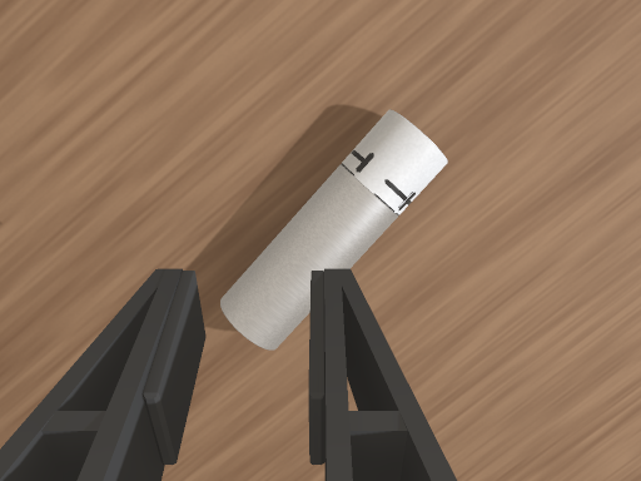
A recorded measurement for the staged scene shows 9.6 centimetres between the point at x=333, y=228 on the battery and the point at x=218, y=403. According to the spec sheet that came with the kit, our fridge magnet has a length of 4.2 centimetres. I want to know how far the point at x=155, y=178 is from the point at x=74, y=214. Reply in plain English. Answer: Measured point to point, the point at x=155, y=178 and the point at x=74, y=214 are 3.3 centimetres apart.
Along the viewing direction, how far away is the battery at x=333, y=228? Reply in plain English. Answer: The distance from the camera to the battery at x=333, y=228 is 18.6 centimetres.
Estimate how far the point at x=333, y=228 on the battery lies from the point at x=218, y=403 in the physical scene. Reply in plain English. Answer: The 3D distance between the point at x=333, y=228 on the battery and the point at x=218, y=403 comes to 9.6 centimetres.
